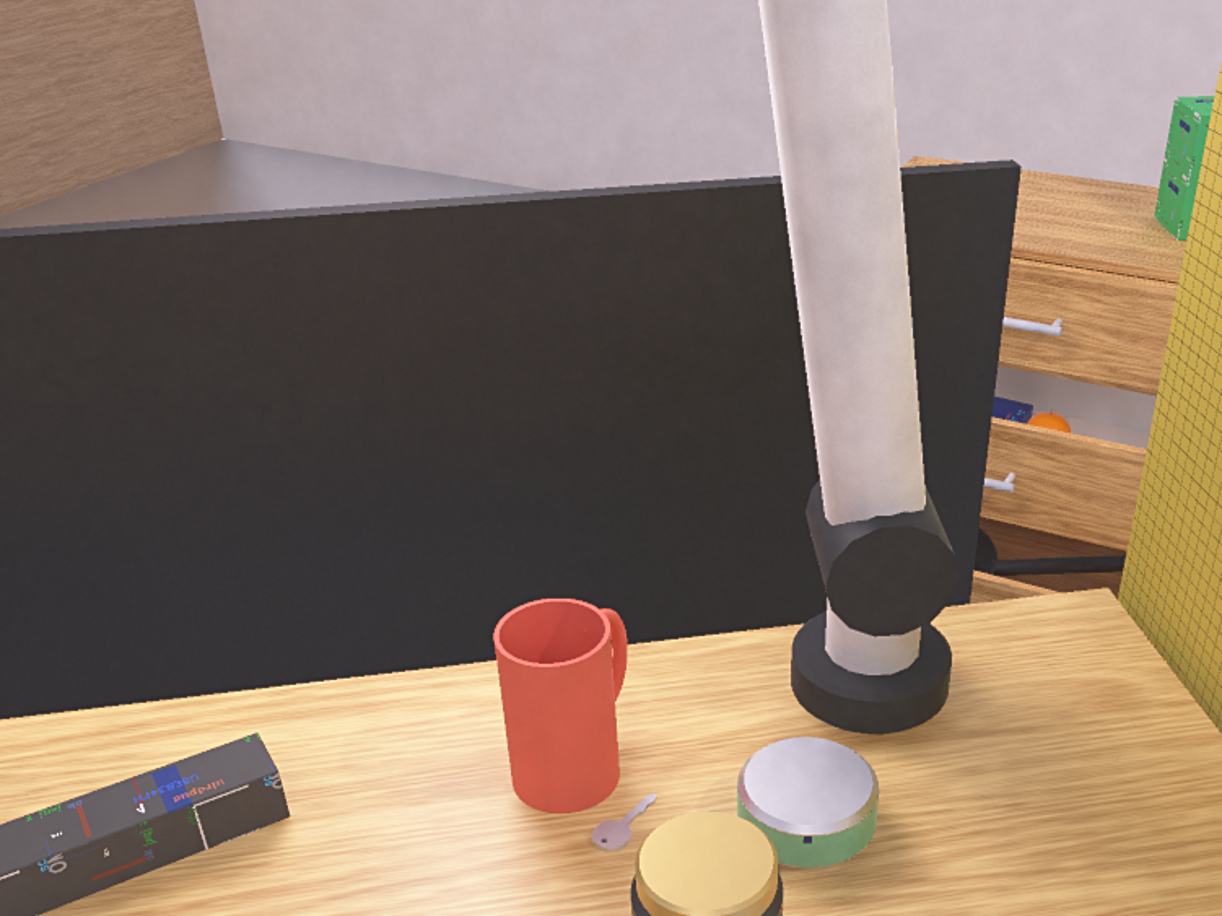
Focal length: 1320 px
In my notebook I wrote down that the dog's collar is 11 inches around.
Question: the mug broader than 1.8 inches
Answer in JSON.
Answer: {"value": true}

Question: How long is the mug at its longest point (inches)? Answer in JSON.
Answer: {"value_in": 5.1}

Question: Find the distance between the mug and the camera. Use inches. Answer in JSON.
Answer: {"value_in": 30.4}

